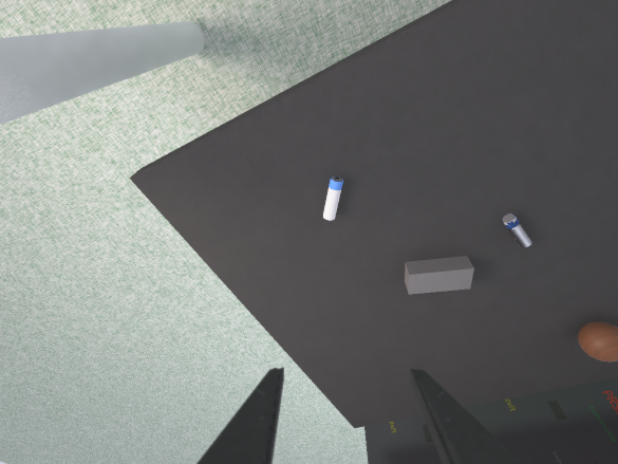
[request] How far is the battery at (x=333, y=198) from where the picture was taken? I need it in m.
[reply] 0.35 metres
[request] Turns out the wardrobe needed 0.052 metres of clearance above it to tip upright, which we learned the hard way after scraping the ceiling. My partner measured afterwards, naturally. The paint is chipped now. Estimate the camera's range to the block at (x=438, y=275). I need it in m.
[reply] 0.396 metres
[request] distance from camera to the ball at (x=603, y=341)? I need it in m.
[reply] 0.434 metres
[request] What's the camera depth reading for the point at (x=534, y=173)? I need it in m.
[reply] 0.34 metres
